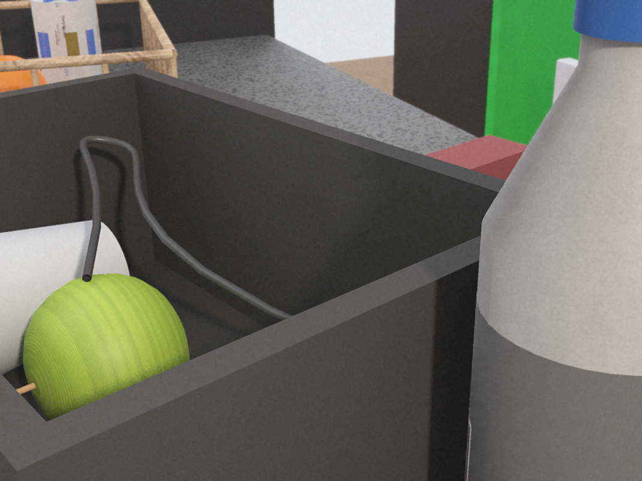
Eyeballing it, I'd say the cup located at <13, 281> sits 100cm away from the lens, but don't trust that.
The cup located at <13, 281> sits 37.9cm from the camera.
